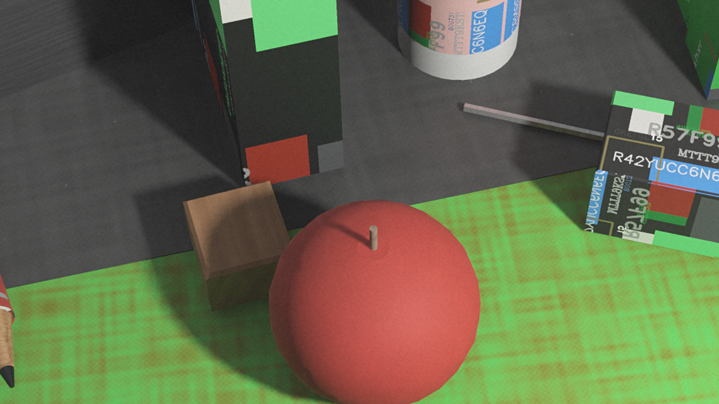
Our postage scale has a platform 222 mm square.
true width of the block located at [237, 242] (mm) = 34
